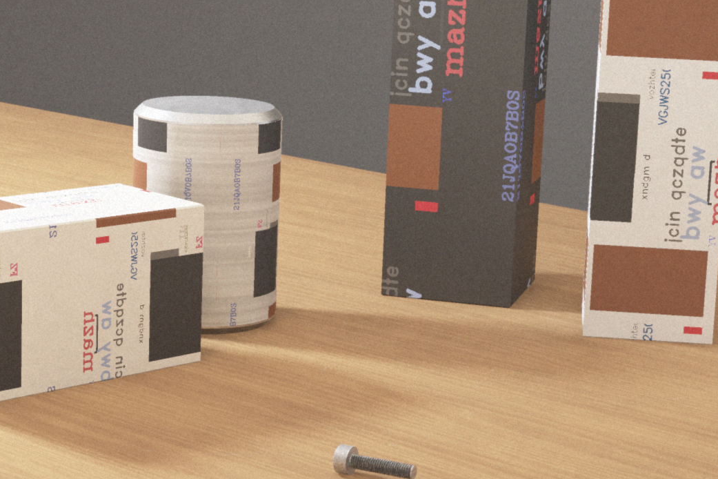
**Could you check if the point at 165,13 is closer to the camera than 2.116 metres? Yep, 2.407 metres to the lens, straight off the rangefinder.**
no

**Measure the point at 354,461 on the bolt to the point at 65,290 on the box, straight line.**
0.21 metres

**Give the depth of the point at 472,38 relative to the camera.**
1.289 metres

